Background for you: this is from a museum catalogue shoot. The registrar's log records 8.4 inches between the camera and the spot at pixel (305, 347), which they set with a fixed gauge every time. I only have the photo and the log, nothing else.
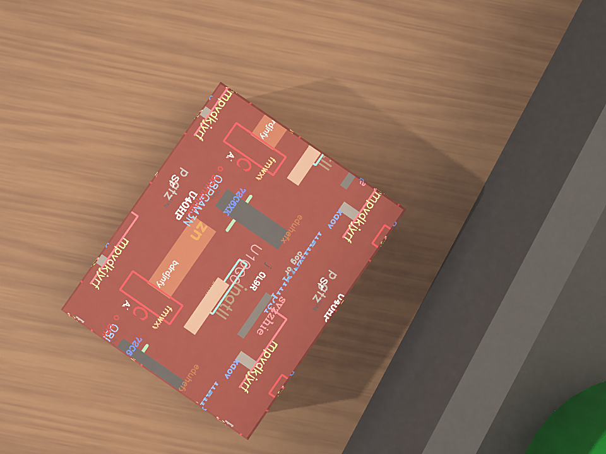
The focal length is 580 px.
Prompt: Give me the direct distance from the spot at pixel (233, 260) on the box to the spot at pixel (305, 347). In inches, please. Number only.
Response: 1.6

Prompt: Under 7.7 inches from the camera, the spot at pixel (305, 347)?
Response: no

